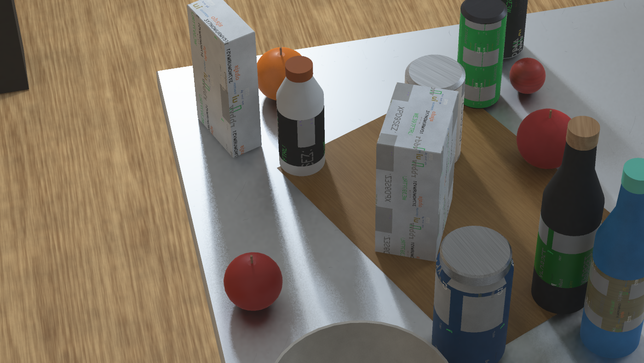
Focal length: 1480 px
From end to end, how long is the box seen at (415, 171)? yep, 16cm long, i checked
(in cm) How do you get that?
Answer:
True size ≈ 16.0 cm (from the question)
Answer: 16.0 cm
